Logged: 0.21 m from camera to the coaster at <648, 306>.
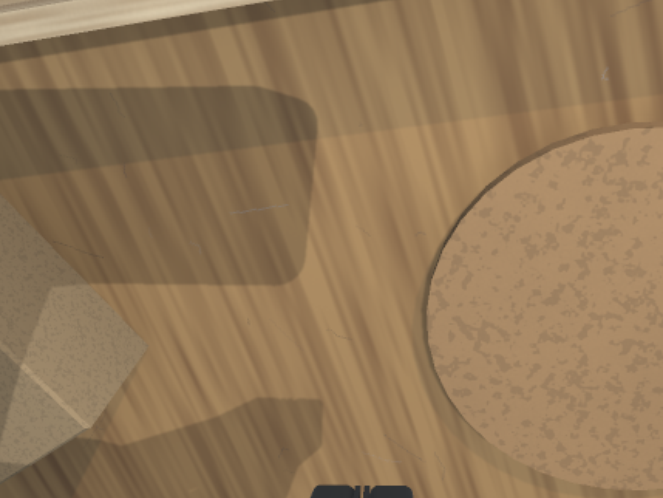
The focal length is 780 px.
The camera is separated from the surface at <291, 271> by 0.233 m.
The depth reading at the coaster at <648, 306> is 0.21 m.
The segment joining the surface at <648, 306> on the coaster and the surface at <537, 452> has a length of 0.061 m.
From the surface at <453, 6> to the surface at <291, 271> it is 0.089 m.
